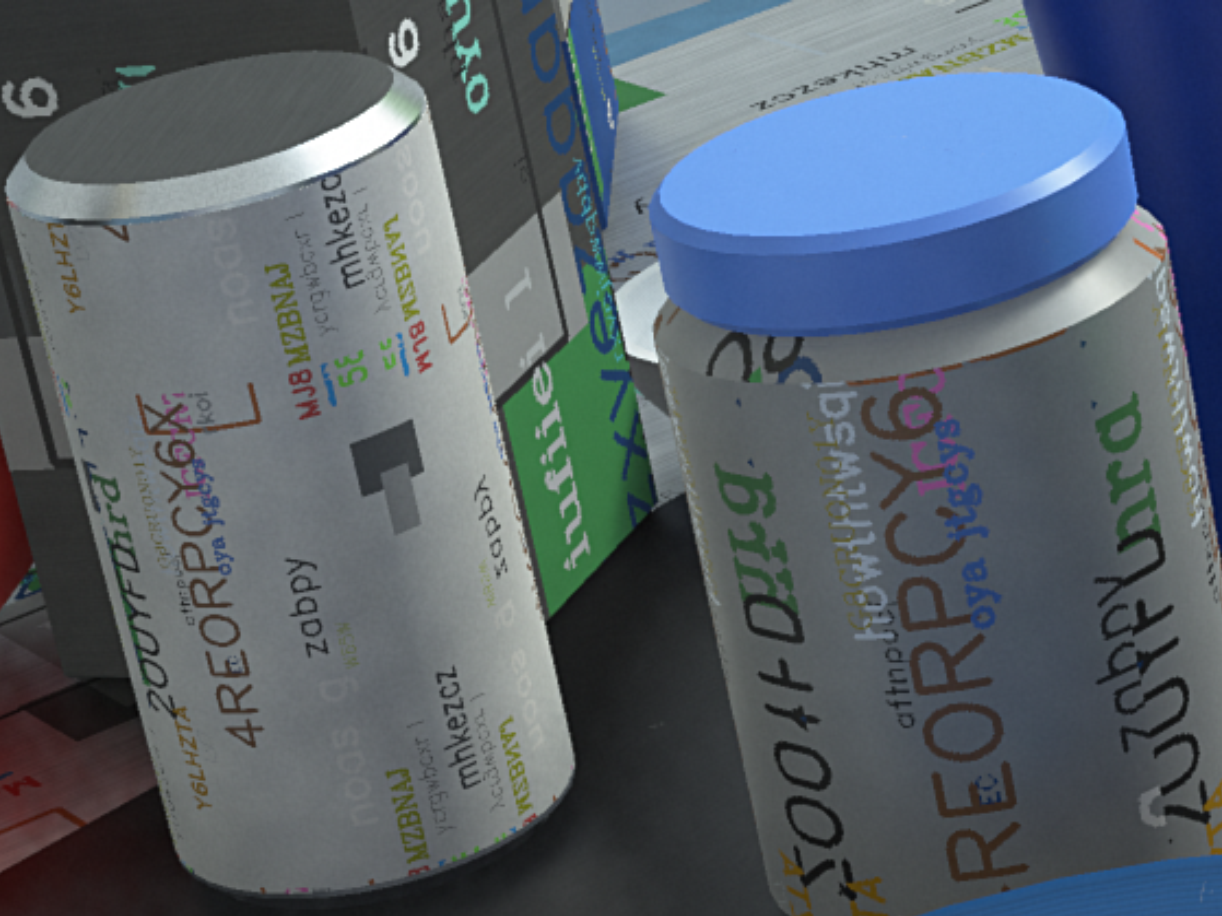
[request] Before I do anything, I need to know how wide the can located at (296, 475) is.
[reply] 6.5 cm
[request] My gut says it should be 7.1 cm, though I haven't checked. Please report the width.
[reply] 6.5 cm
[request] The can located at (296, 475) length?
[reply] 13.3 cm
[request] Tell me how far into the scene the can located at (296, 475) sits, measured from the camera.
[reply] 85 cm
